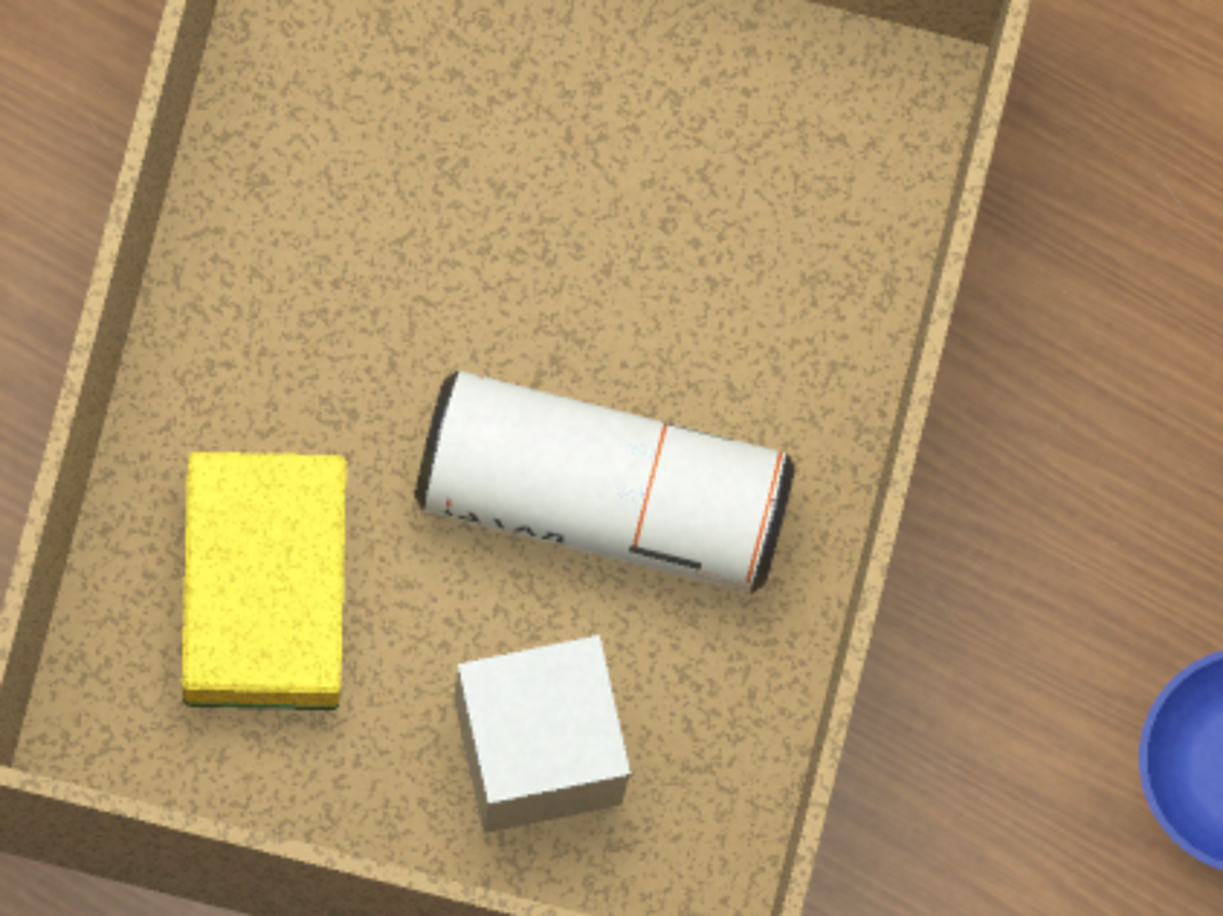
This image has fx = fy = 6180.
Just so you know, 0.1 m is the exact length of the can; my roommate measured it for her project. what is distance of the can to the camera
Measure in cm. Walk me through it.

True span ≈ 10.0 cm, as given
Edges: (427, 437), (781, 526)
Apparent span = sqrt((781 - 427)^2 + (526 - 437)^2) = 365 px
Distance = focal length * true span / apparent span = 6180 * 10.0 / 365 = 169.3 cm
